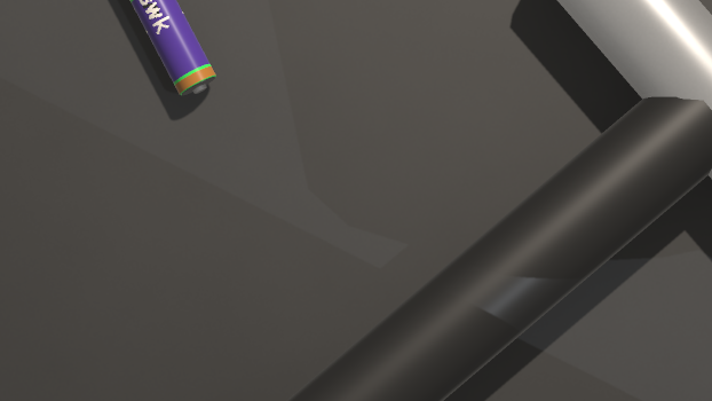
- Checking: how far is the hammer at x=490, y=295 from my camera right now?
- around 61.5cm
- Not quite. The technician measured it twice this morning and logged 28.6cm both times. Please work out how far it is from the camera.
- 28.6cm
